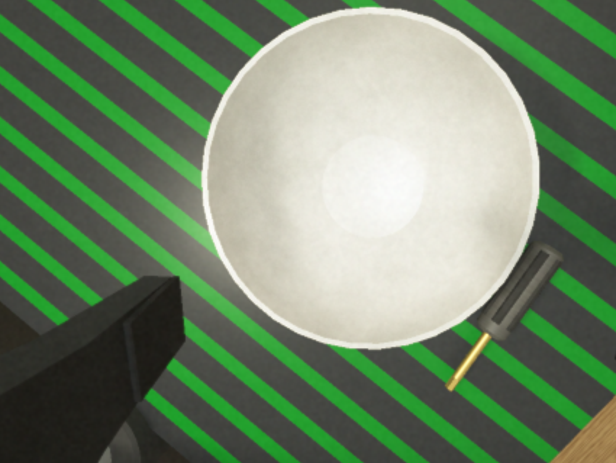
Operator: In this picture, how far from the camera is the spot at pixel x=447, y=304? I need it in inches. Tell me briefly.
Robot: 9.1 inches, roughly.
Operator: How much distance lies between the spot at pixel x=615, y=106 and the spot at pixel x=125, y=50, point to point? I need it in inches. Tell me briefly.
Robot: Roughly 14.1 inches.
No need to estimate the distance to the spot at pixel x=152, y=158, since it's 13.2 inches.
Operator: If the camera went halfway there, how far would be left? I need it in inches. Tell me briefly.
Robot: It works out to 6.6 inches.
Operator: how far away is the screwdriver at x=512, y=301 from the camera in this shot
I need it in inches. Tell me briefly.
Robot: 10 inches.
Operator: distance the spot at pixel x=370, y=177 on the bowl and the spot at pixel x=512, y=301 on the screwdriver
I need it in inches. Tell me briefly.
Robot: Straight line: 5 inches.
